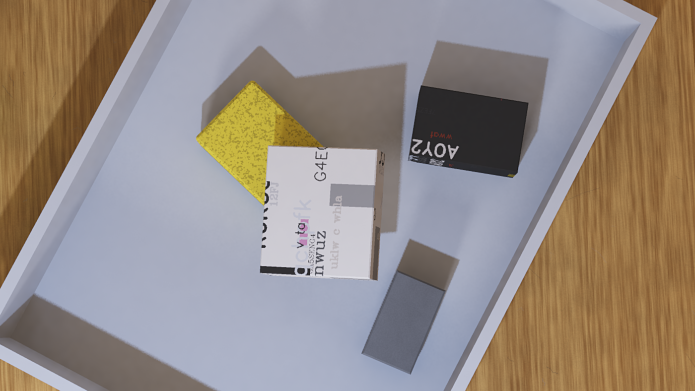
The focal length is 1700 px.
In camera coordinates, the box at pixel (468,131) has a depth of 45.3 inches.
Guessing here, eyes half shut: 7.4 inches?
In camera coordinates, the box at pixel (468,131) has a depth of 45.3 inches.
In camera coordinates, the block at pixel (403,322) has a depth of 45.2 inches.
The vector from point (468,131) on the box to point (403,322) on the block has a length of 5.4 inches.
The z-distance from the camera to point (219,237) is 46.7 inches.
